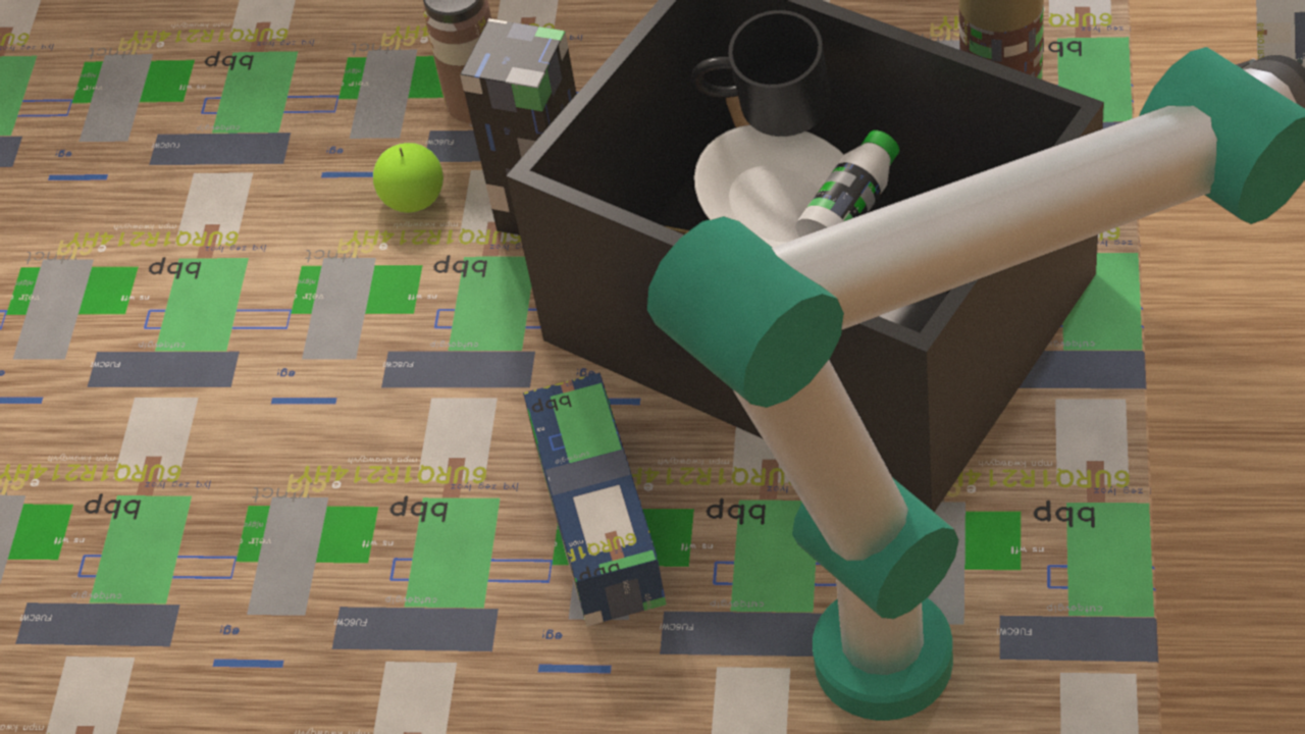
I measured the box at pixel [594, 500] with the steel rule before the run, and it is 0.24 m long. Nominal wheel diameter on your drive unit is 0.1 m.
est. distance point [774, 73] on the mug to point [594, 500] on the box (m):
0.48
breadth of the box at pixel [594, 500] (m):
0.08
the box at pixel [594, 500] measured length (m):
0.24
